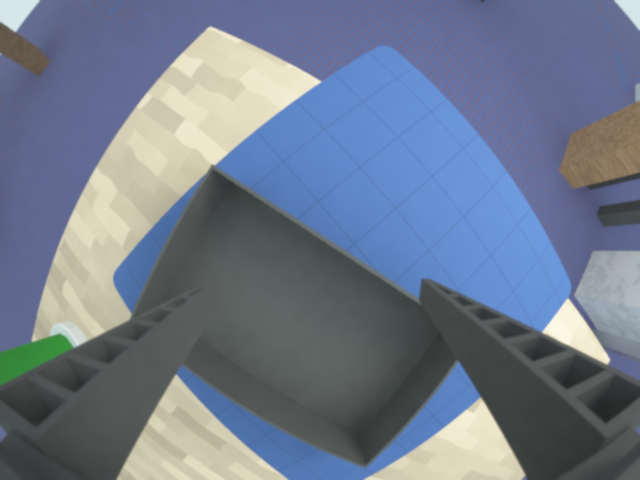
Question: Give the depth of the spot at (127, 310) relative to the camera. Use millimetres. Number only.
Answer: 258

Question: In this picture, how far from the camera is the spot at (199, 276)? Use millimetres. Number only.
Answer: 253

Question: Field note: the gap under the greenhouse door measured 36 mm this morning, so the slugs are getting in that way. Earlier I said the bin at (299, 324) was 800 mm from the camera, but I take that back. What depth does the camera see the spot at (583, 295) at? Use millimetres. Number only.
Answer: 844

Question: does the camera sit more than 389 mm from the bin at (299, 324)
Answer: No

